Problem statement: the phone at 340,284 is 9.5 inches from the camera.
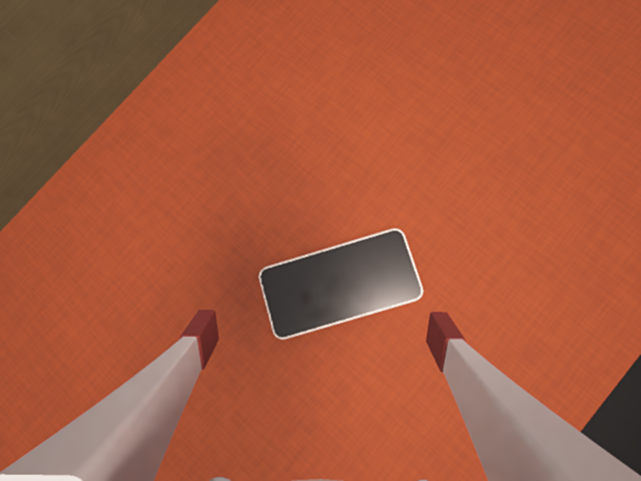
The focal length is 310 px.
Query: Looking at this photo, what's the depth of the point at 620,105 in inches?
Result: 9.9 inches
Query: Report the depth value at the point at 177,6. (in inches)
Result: 17 inches
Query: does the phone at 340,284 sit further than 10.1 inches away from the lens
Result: no
